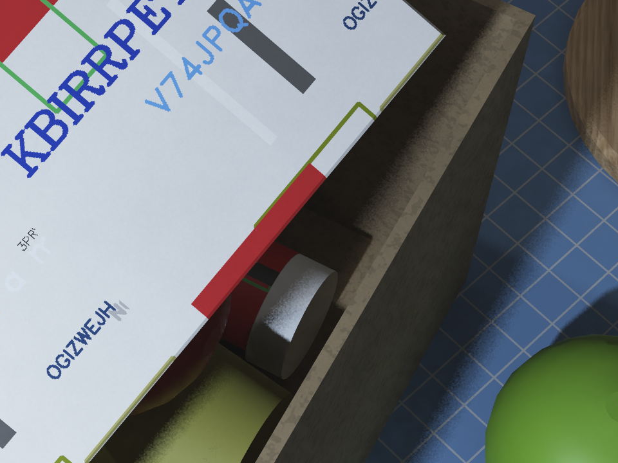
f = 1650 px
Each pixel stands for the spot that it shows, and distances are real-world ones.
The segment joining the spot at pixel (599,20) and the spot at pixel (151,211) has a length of 344 millimeters.
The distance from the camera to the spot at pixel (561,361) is 558 millimeters.
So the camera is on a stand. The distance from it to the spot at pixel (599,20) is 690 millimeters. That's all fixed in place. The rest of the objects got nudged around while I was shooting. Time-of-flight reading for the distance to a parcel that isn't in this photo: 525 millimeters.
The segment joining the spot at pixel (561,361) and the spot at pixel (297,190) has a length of 181 millimeters.
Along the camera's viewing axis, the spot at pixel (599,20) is 690 millimeters out.
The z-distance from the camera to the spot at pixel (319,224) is 649 millimeters.
